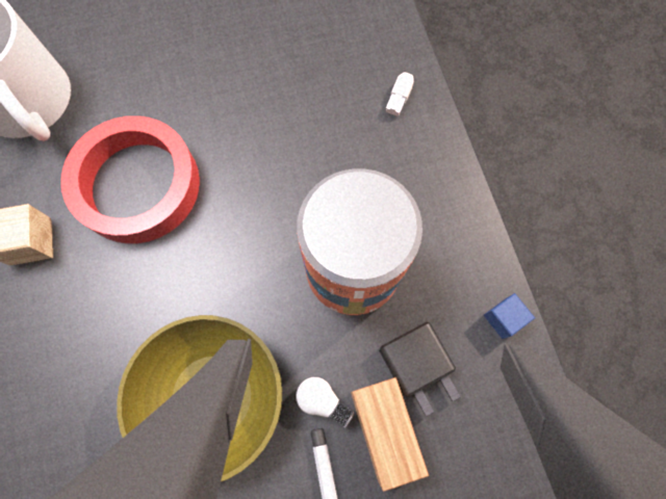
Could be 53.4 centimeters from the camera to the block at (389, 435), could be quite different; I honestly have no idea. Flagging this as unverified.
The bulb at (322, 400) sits 34.3 centimeters from the camera.
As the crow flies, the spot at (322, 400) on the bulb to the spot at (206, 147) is 23.2 centimeters.
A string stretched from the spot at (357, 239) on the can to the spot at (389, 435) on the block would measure 13.5 centimeters.
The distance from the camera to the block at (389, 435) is 32.5 centimeters.
